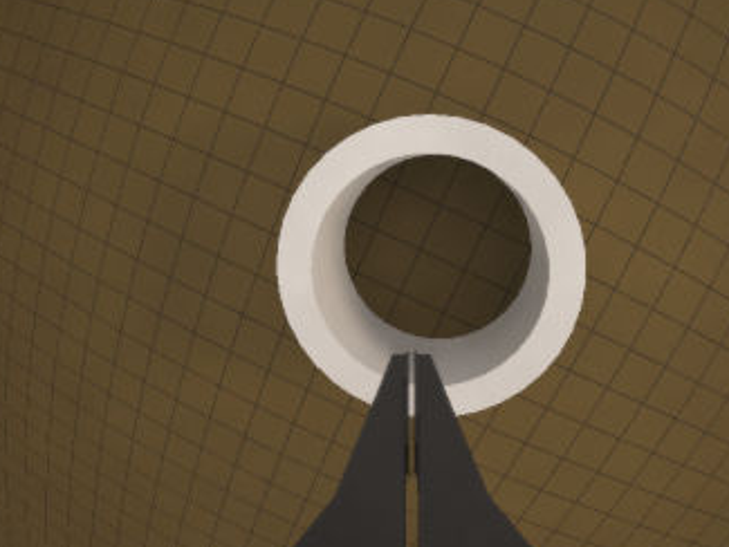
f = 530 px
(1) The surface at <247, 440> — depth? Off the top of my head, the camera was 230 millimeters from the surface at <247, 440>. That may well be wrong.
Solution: Approximately 248 millimeters.
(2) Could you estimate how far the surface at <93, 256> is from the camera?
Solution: Approximately 243 millimeters.
